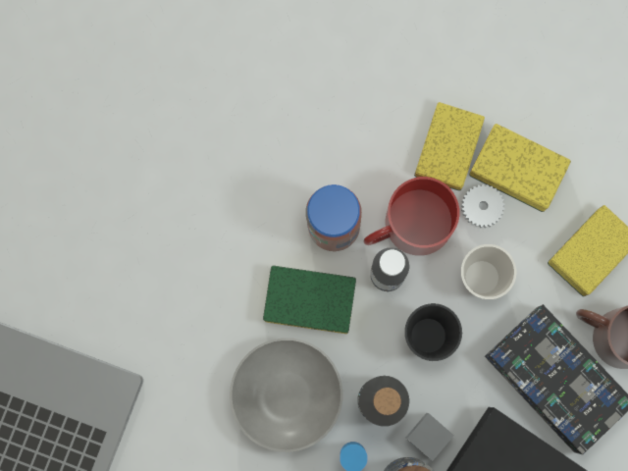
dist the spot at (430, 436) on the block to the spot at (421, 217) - 0.29m
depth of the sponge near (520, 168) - 1.58m
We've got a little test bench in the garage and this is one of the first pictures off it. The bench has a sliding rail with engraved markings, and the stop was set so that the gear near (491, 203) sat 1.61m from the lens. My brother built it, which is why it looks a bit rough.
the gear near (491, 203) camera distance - 1.61m
